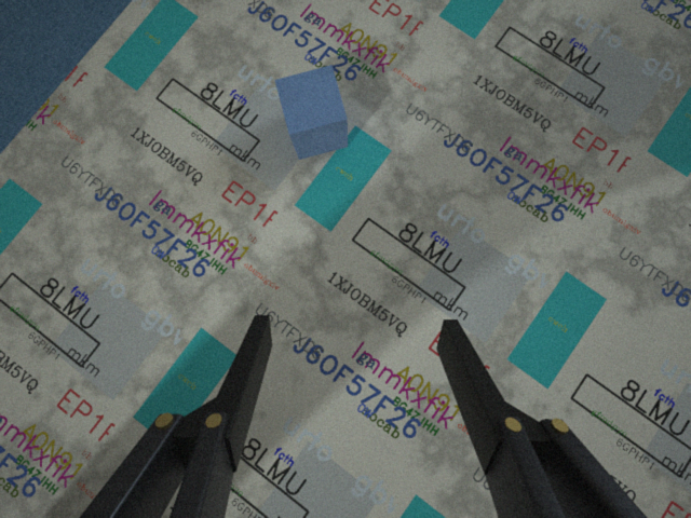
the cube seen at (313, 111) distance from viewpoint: 20.2 cm
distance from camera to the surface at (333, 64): 24.8 cm
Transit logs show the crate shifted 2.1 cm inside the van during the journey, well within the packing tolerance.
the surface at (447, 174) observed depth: 23.8 cm
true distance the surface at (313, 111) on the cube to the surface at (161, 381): 22.5 cm
